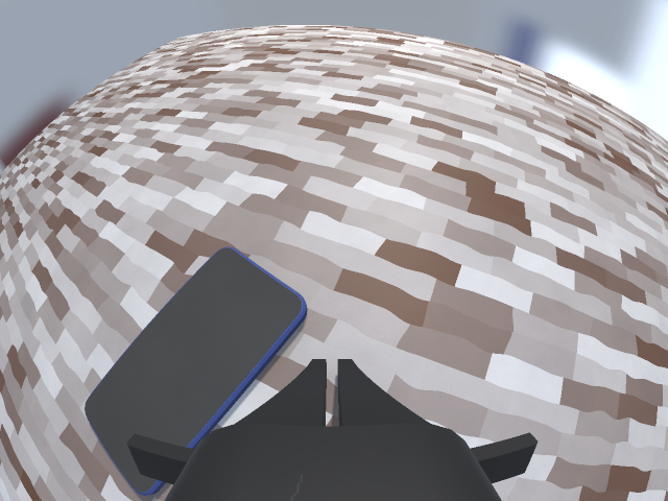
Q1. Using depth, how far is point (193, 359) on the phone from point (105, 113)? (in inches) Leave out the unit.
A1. 19.7

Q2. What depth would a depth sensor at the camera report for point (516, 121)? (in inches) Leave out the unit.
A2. 10.3

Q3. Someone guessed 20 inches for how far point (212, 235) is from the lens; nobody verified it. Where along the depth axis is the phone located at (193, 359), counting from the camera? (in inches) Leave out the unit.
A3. 5.2

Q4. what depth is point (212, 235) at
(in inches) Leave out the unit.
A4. 7.4

